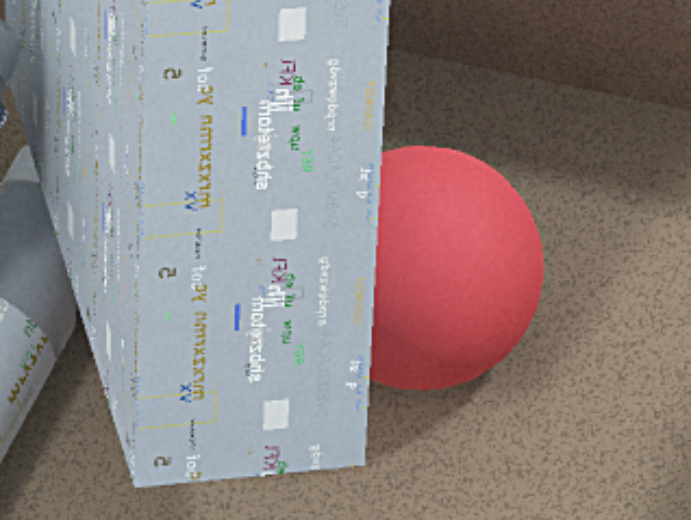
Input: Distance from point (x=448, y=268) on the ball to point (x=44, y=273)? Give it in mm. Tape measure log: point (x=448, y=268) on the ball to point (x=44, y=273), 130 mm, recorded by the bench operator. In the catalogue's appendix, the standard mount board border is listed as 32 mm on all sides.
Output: 130 mm
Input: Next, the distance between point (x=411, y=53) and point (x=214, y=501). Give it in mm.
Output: About 164 mm
